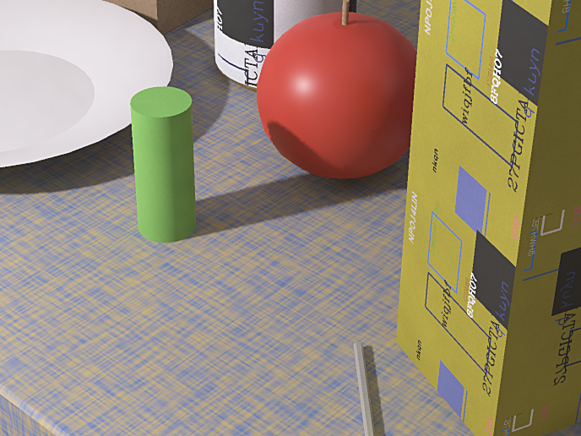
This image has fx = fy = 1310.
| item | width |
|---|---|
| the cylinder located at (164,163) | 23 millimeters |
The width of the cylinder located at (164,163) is 23 millimeters.
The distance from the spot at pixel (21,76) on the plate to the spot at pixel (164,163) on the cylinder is 153 millimeters.
